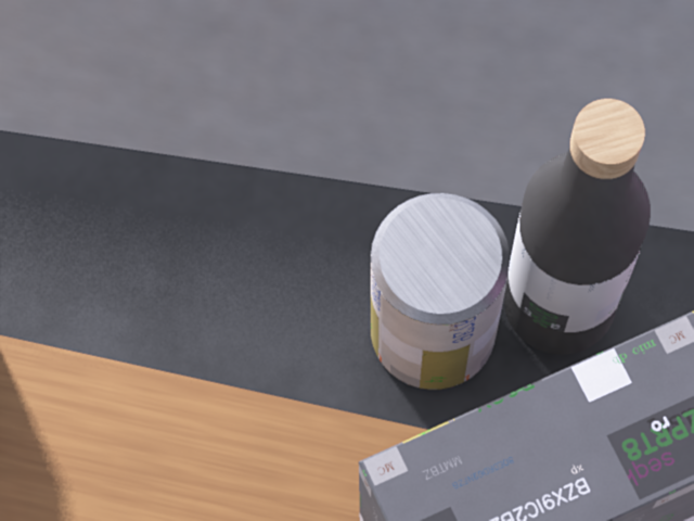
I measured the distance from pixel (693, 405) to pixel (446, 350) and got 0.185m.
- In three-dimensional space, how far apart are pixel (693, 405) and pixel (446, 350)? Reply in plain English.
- The straight-line distance between pixel (693, 405) and pixel (446, 350) is 0.185m.
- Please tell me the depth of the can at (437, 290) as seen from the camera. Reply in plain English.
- Along the camera's viewing axis, the can at (437, 290) is 0.939m out.
